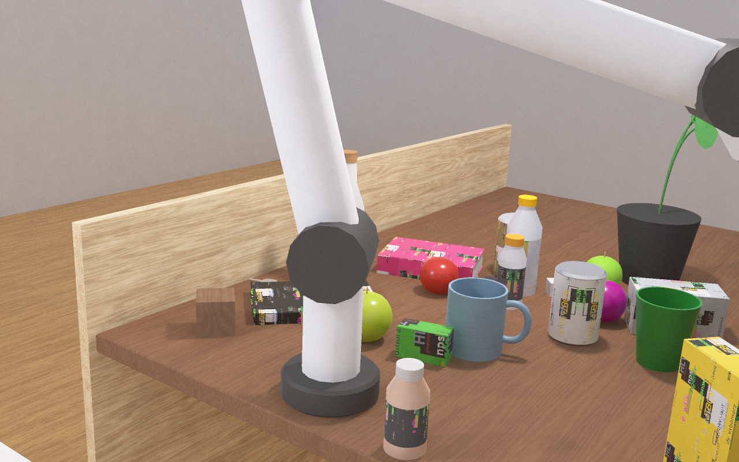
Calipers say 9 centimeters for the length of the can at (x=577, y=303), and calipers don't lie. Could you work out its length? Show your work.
Physical size ≈ 9.0 cm (from the question)
No estimate is needed, so the answer is 9.0 cm.
